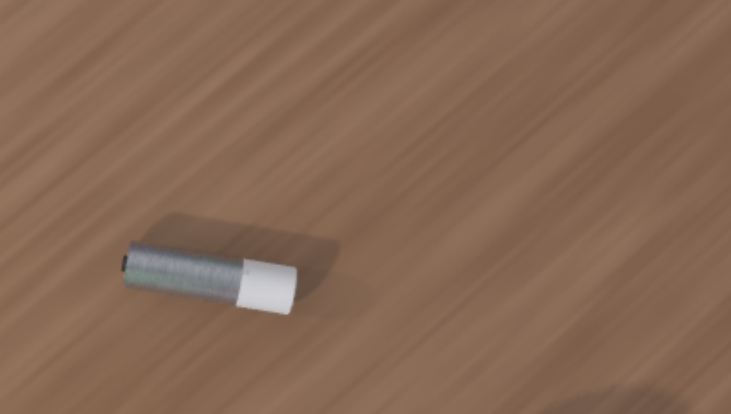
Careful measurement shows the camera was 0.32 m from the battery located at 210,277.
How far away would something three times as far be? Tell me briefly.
It works out to 0.96 m.

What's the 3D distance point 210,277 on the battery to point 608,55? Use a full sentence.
Going straight from point 210,277 on the battery to point 608,55 covers 0.15 m.

